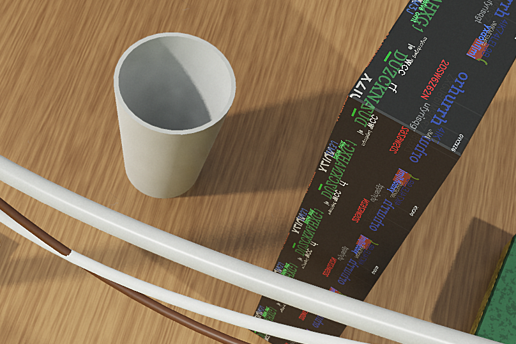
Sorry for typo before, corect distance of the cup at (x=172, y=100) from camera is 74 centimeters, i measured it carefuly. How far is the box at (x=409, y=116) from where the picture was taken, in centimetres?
43.6 cm.
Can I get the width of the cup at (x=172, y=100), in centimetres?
7.5 cm.
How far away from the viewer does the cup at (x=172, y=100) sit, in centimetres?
74 cm.
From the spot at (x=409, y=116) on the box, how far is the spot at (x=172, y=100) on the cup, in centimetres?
31.7 cm.
